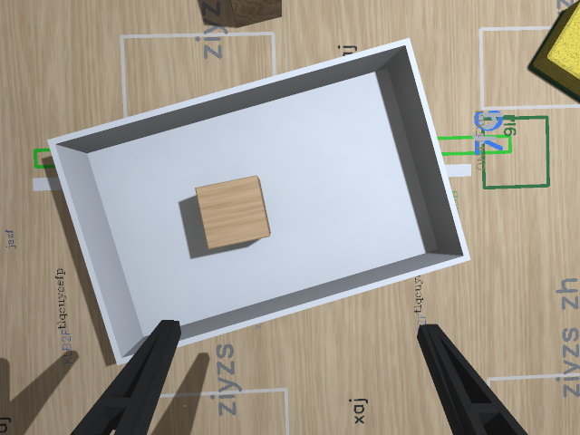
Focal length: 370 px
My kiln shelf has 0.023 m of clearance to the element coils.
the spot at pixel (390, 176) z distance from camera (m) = 0.358
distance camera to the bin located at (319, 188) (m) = 0.356
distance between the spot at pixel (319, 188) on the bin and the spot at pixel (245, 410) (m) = 0.23
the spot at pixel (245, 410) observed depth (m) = 0.363
